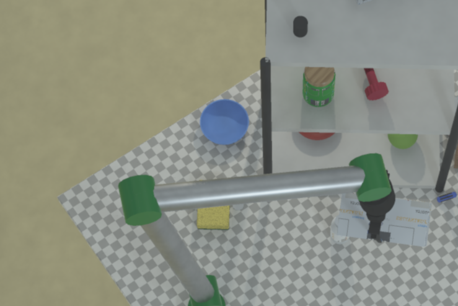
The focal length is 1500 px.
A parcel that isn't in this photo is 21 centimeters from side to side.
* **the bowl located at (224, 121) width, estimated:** 11 centimeters
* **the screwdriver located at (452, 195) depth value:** 343 centimeters
